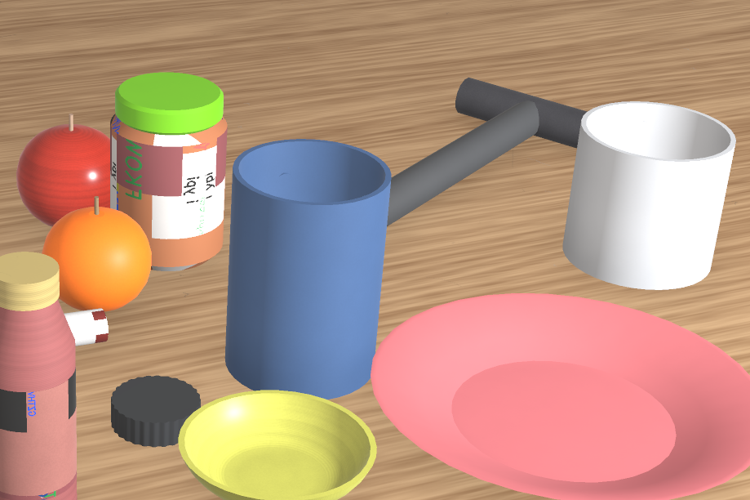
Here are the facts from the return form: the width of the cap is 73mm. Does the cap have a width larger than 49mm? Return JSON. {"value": true}
